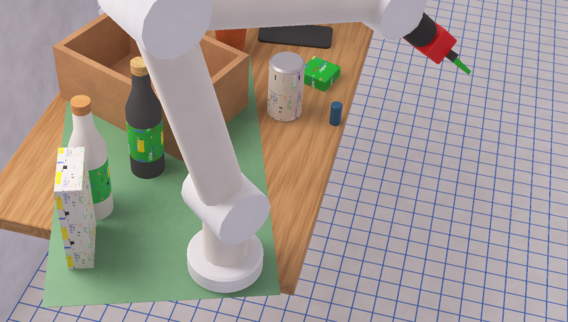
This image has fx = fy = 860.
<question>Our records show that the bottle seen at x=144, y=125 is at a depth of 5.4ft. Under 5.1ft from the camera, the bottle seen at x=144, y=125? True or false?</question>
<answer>false</answer>
